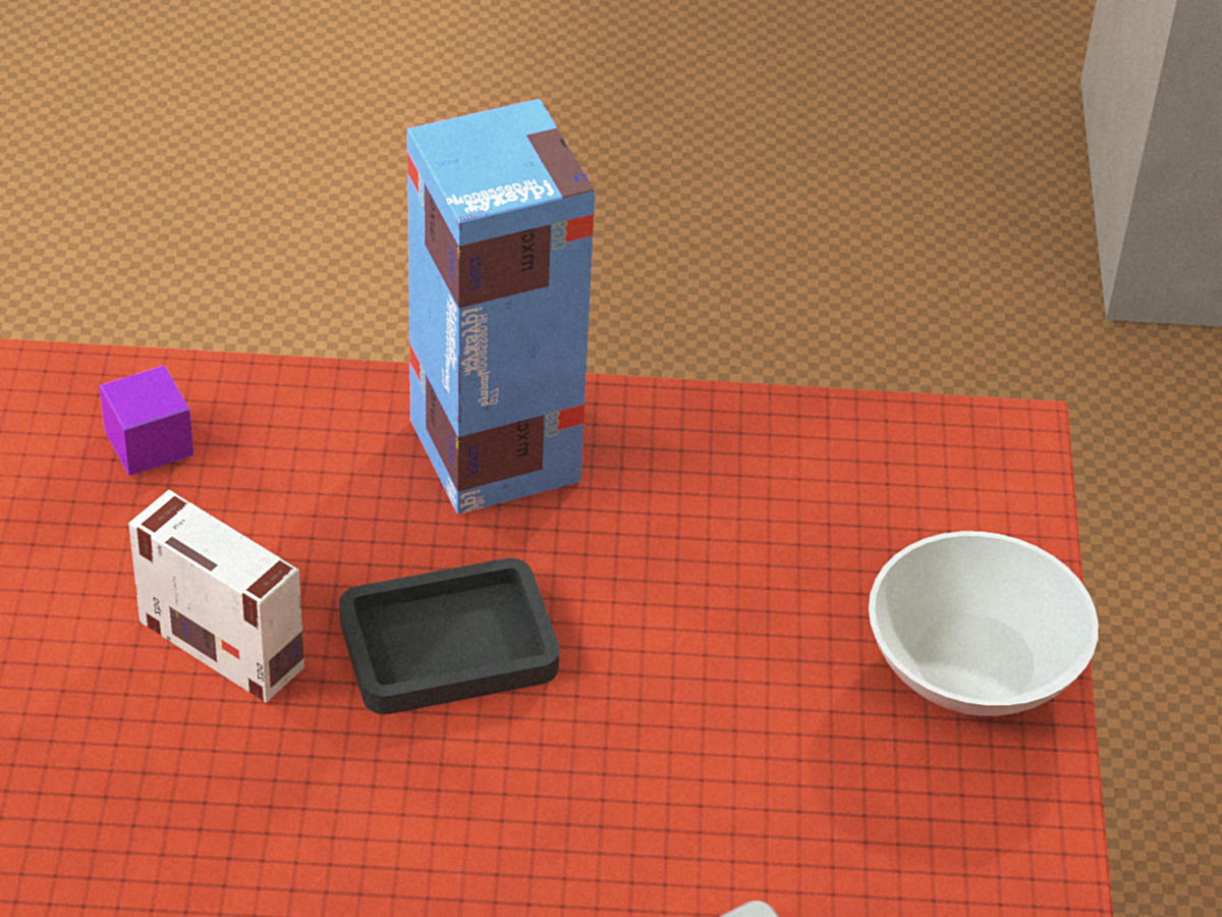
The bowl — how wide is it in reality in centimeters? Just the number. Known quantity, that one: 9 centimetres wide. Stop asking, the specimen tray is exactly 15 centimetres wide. 9
